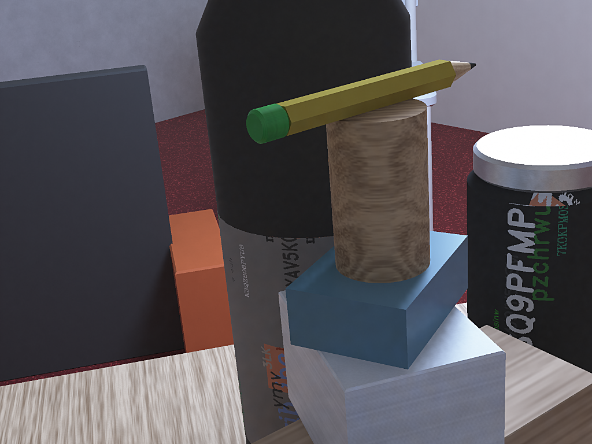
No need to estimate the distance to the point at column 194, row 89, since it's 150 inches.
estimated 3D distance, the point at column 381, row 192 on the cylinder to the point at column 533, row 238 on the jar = 8 inches
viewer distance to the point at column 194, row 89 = 150 inches
